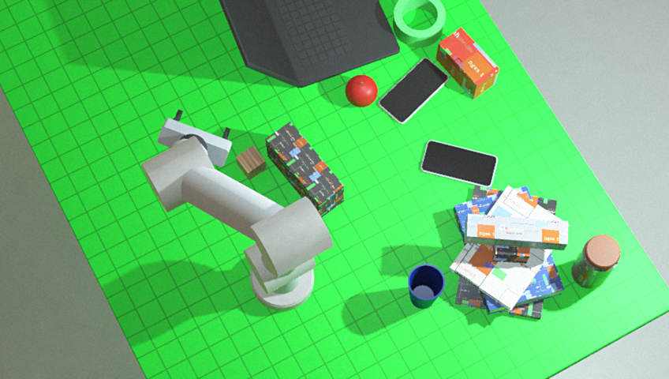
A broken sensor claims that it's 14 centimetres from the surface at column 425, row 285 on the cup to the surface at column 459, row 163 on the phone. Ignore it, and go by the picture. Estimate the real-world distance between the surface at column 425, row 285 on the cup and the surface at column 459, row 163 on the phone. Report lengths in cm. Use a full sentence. The direct distance between the surface at column 425, row 285 on the cup and the surface at column 459, row 163 on the phone works out to 27 centimetres.
